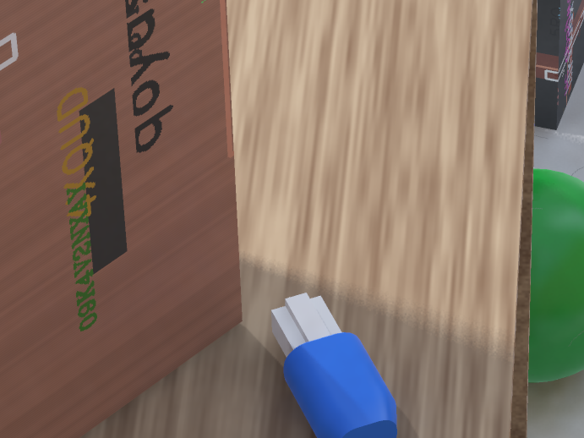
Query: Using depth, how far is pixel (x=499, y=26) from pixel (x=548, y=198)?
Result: approximately 0.251 meters
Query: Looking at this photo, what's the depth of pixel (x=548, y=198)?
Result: approximately 1.14 meters
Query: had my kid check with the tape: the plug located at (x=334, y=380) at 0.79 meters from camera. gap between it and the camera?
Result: 0.79 meters
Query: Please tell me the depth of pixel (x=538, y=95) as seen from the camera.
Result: approximately 1.253 meters
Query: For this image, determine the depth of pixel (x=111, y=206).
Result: approximately 0.764 meters
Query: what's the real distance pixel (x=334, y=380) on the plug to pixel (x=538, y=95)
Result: approximately 0.475 meters
